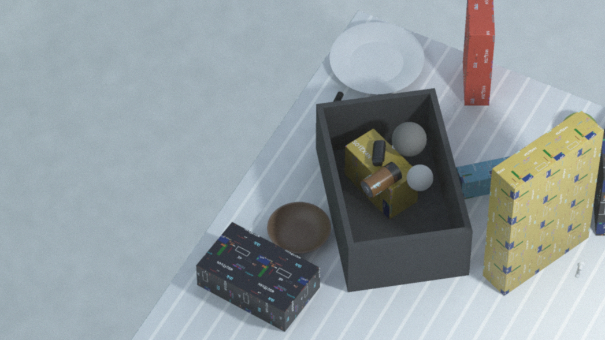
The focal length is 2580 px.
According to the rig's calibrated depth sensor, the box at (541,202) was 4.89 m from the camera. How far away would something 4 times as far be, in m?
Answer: 19.56
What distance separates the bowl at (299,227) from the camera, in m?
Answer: 5.15
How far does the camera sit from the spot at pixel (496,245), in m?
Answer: 4.96
